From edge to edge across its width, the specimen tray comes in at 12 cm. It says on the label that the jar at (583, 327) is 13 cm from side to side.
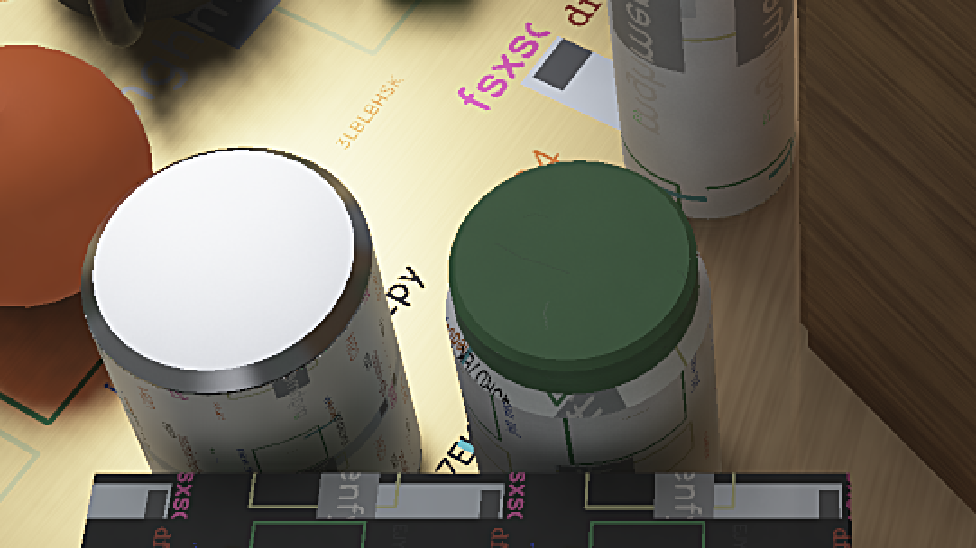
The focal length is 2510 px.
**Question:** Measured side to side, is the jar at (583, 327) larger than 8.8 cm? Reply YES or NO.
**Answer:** YES

